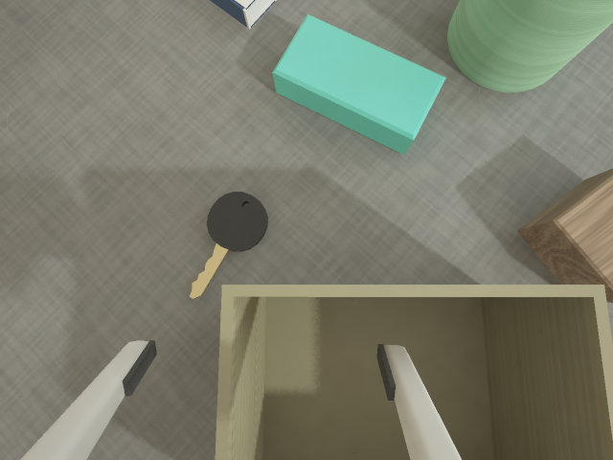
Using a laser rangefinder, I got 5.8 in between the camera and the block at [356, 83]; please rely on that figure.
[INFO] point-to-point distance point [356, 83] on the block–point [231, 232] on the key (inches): 3.2
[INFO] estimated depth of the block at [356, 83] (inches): 5.8
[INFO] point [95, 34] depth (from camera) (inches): 6.9
